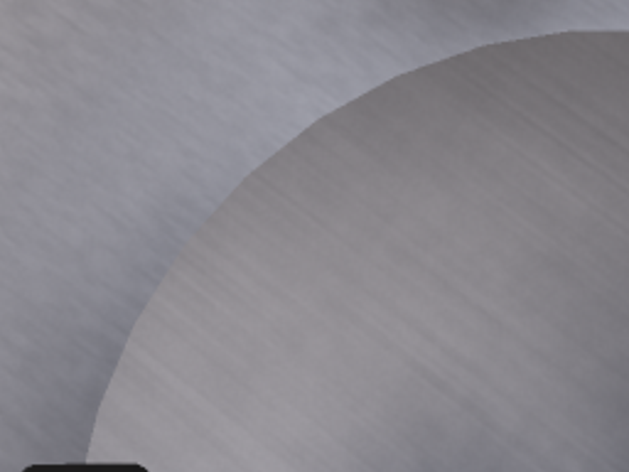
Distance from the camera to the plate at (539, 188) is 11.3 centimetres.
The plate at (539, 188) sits 11.3 centimetres from the camera.
